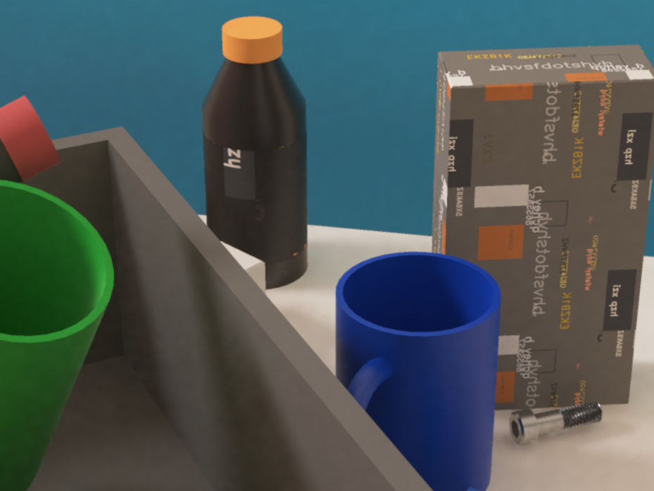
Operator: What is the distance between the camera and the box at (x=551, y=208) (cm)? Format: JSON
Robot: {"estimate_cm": 74}
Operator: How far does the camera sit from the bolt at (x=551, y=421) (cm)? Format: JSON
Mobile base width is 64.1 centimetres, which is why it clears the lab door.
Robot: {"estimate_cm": 76.5}
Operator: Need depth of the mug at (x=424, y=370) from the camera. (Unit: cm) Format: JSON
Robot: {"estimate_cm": 68.3}
